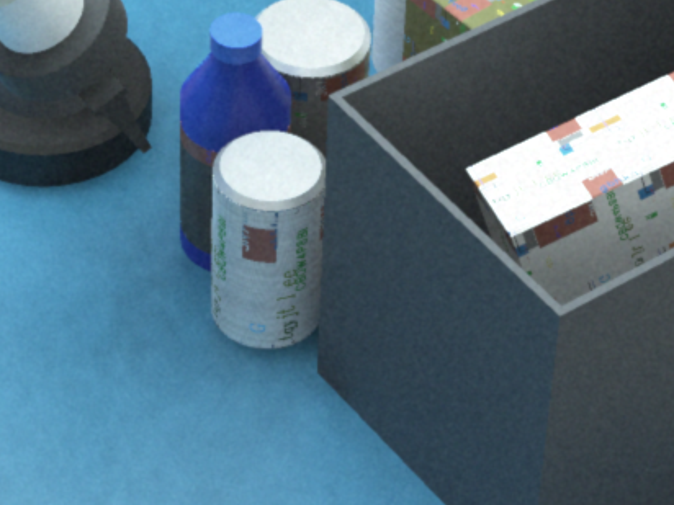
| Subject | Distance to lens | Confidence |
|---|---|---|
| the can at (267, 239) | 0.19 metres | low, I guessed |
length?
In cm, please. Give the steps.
Depth ≈ 186.7 cm
Edge pixels: (266, 348), (269, 131)
Apparent size = √((269 - 266)² + (348 - 131)²) = 217 px
Focal length ≈ 3210 px
Actual size = depth · apparent size / focal length = 186.7 · 217 / 3210 = 12.6 cm
